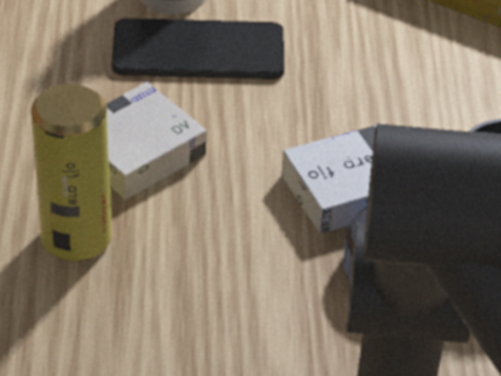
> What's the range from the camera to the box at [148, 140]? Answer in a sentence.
I'd estimate 130 centimeters.
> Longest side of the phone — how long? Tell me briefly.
Around 14.4 centimeters long.
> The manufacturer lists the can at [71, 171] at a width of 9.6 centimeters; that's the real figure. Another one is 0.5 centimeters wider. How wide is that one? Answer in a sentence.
That comes to 10.1 centimeters.
